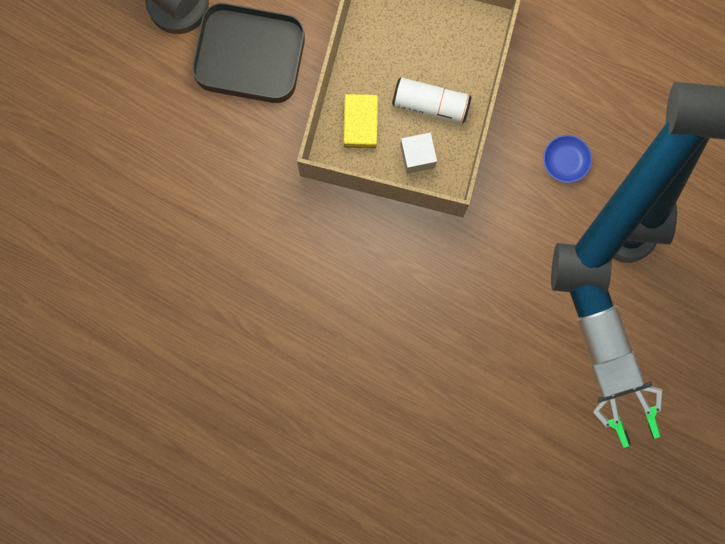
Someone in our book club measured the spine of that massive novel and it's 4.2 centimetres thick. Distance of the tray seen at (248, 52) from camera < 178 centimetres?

no

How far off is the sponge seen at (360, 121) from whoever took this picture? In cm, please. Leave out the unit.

228

